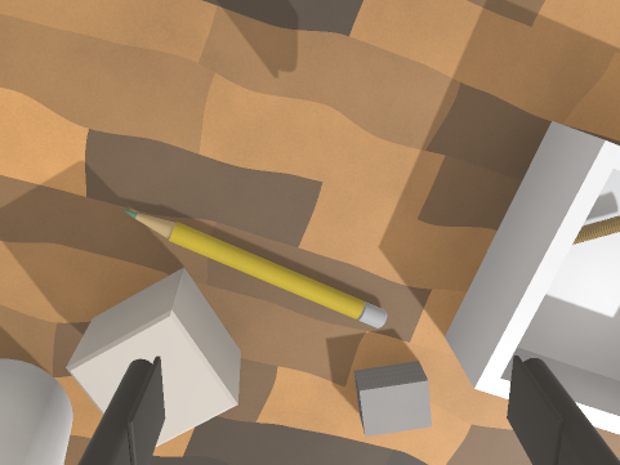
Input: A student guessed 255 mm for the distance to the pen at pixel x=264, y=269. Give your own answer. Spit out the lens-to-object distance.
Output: It's about 247 mm away.
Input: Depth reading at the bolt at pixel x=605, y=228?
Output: Approximately 248 mm.
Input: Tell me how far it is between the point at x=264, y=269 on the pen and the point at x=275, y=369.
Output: 47 mm or so.
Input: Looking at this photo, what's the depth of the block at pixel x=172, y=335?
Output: 215 mm.
